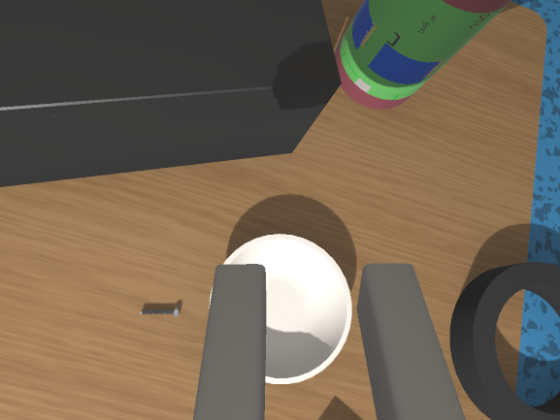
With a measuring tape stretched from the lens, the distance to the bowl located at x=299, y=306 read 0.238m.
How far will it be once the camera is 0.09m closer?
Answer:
0.148m
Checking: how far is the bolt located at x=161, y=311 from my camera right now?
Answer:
0.222m
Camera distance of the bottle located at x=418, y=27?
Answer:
0.208m
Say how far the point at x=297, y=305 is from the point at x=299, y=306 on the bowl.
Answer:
0.001m
